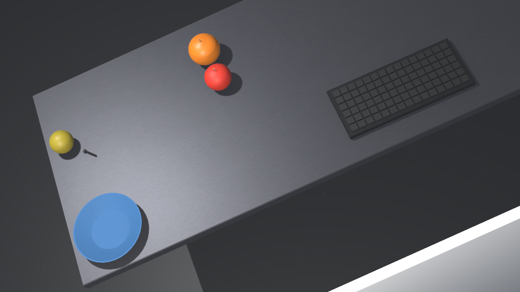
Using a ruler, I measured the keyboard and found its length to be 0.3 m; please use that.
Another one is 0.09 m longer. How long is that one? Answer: It works out to 0.39 m.
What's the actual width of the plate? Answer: 0.16 m
